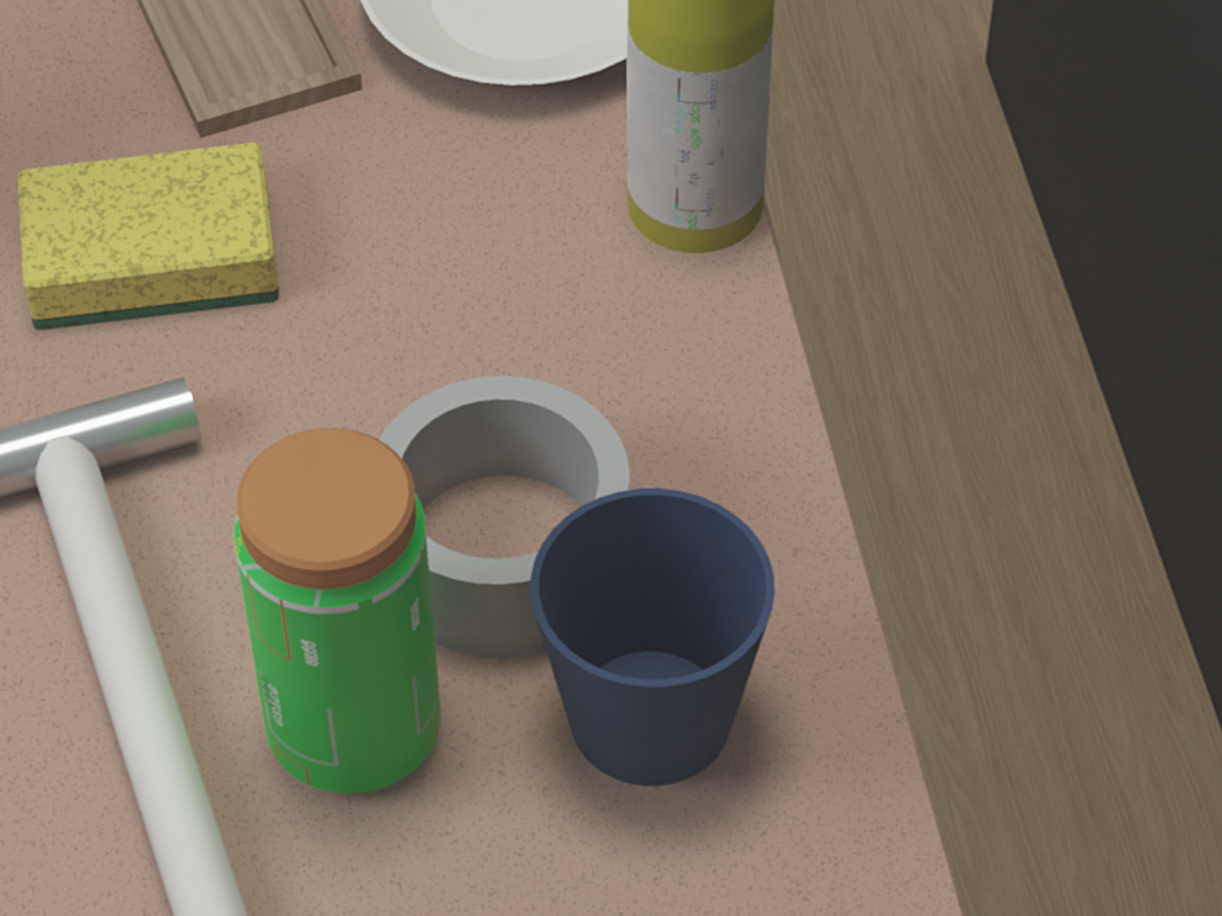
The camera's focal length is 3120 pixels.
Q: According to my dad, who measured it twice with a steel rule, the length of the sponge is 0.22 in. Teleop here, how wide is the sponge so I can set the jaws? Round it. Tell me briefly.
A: Maybe 3 in.
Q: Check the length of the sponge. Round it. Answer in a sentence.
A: It looks closer to 4 in, so I'd double-check that 0.22 in.
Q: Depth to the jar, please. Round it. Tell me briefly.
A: Around 41 in.
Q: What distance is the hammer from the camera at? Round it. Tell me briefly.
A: About 46 in from the camera.
